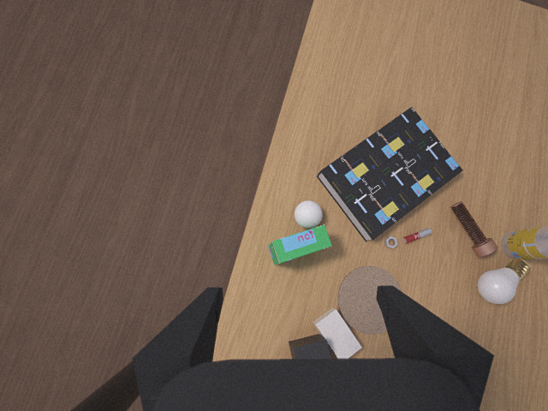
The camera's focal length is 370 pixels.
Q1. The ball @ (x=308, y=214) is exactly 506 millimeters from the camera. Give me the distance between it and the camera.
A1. 506 millimeters.

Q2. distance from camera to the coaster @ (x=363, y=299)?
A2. Around 527 millimeters.

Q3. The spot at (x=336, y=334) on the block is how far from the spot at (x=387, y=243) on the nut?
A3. Around 151 millimeters.

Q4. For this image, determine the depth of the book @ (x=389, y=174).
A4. Around 540 millimeters.

